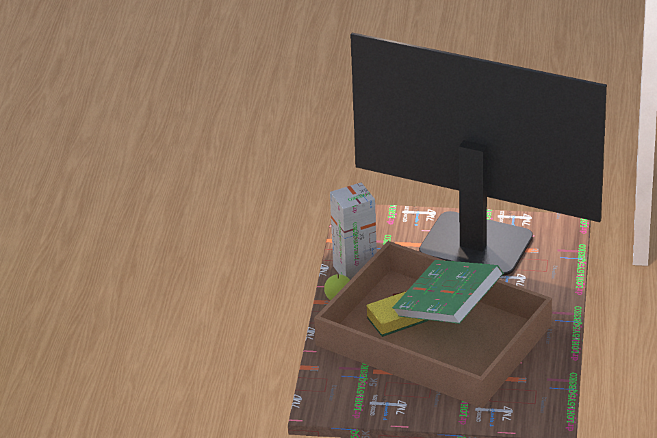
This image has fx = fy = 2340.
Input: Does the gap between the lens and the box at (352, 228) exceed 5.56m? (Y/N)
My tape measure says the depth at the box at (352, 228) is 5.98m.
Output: Y
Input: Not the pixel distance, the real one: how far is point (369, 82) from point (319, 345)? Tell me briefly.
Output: Measured point to point, point (369, 82) and point (319, 345) are 0.69m apart.
